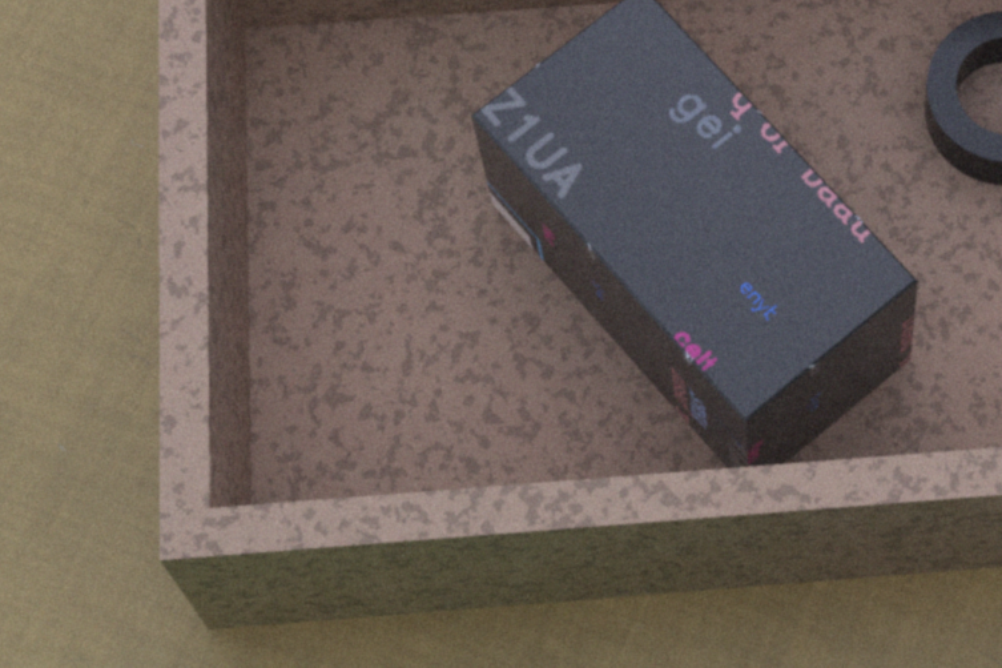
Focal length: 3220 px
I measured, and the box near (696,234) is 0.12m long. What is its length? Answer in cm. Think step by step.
Actual size ~ 12.0 cm (from the question)
No estimate is needed, so the answer is 12.0 cm.
